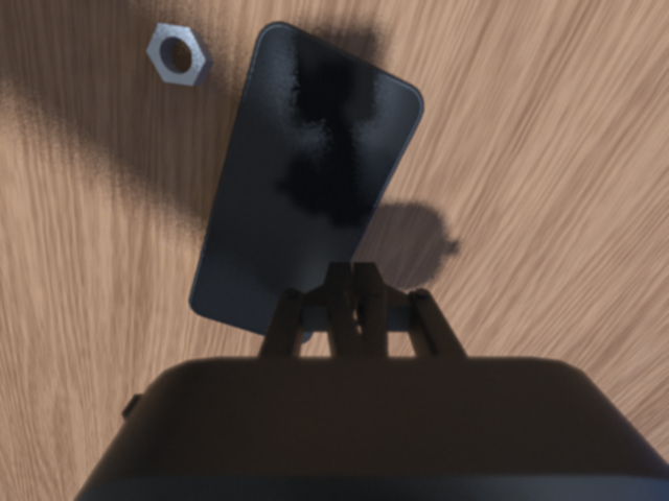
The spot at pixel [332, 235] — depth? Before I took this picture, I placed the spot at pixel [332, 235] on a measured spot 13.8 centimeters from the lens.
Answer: 13.8 centimeters
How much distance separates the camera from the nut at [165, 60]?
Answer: approximately 11 centimeters
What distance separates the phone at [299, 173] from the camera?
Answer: approximately 12.6 centimeters
